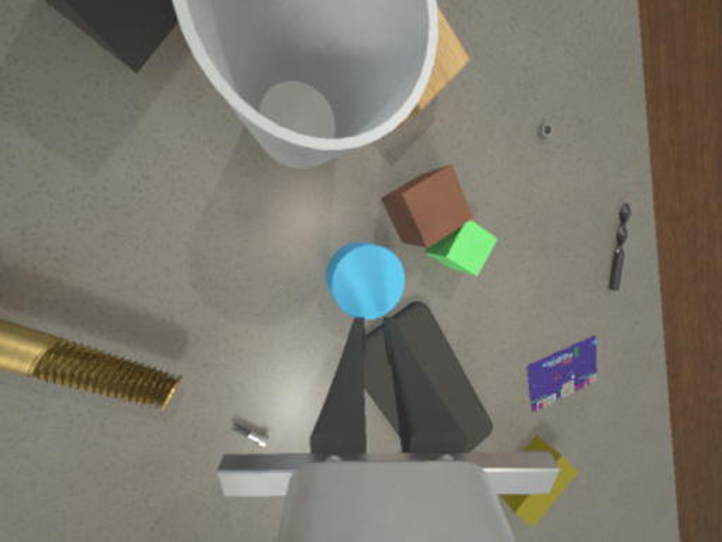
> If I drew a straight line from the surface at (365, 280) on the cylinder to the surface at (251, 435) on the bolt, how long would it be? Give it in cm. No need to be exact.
Around 13 centimetres
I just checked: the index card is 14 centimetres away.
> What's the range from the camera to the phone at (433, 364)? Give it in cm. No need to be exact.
Around 22 centimetres
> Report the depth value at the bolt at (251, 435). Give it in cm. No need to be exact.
Around 19 centimetres
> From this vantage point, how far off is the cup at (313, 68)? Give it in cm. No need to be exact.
Around 15 centimetres
